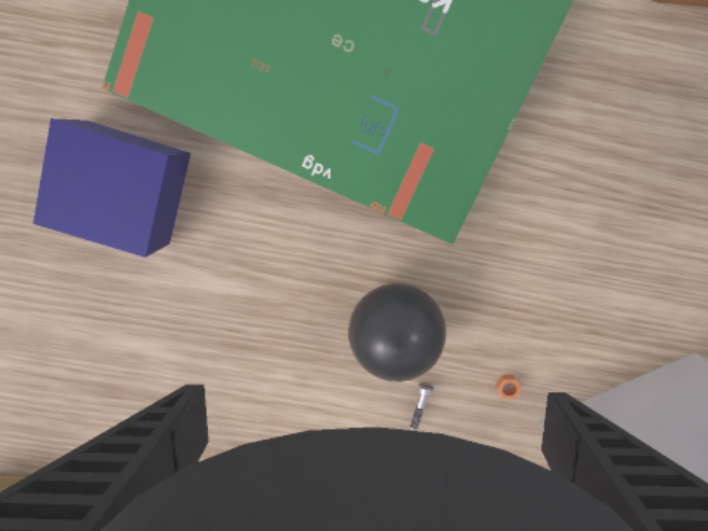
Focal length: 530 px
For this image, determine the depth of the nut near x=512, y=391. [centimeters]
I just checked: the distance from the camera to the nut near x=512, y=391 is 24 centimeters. That's 24 cm.
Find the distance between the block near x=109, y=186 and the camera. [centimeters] The camera is 19.9 cm from the block near x=109, y=186.
